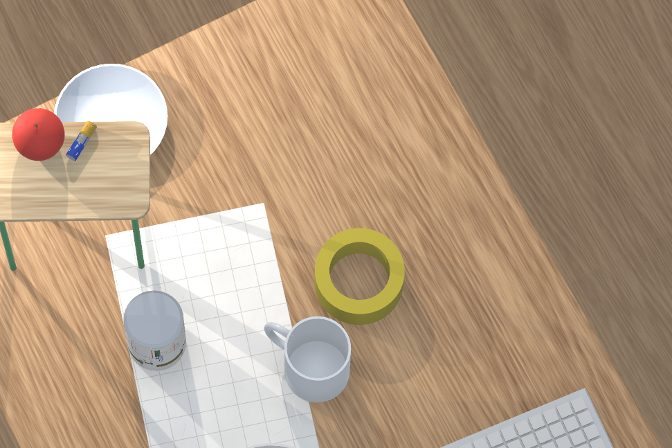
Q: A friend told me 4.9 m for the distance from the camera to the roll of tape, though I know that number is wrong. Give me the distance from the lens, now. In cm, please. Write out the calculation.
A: Real size: about 11.1 cm
Endpoints: (315, 274), (404, 278)
Apparent size = sqrt((404 - 315)^2 + (278 - 274)^2) = 89 px
Focal length: about 3250 px
Depth = focal length * real size / apparent size = 3250 * 11.1 / 89 = 405.3 cm
